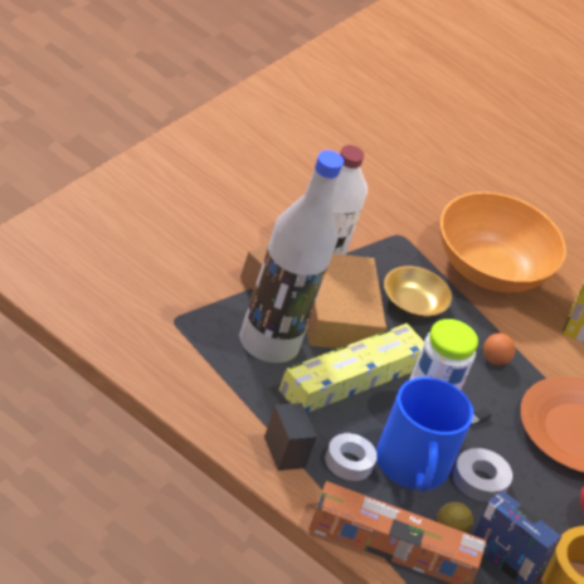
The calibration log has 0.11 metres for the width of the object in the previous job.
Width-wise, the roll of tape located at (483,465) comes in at 0.07 metres.
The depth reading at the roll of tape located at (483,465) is 3.06 metres.
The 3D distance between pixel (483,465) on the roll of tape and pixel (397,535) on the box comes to 0.21 metres.
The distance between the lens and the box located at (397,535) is 2.91 metres.
